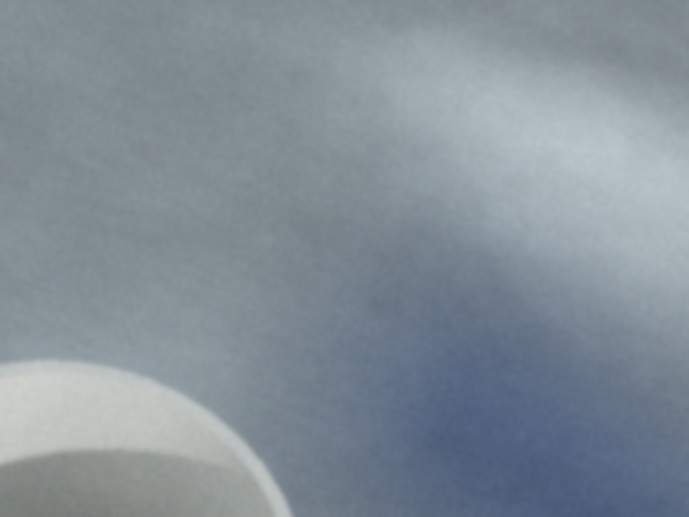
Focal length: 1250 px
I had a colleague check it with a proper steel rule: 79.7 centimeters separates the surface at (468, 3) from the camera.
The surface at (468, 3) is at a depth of 79.7 centimeters.
